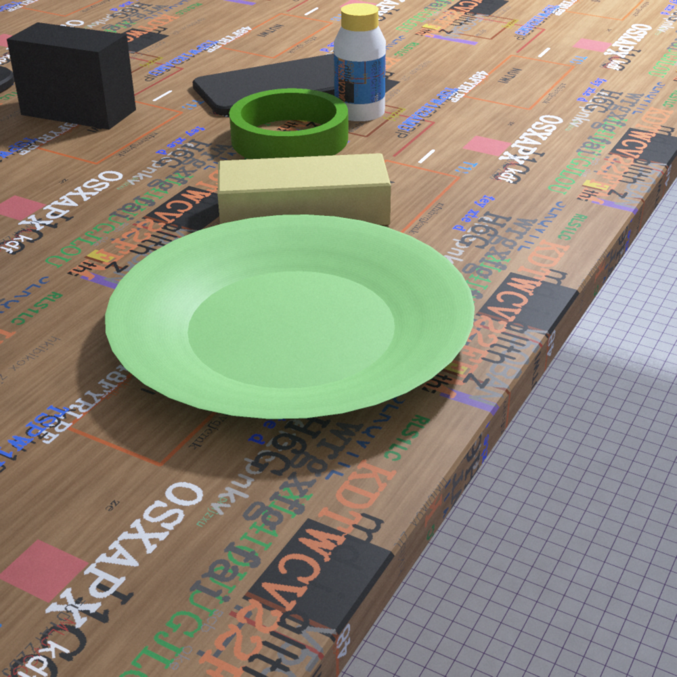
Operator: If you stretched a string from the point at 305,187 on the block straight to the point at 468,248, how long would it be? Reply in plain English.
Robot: Just about 11.7 cm.
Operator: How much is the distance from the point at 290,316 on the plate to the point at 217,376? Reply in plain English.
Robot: The distance is about 7.2 cm.
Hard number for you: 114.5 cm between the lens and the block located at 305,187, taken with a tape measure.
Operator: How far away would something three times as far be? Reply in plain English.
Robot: That comes to 343.5 cm.
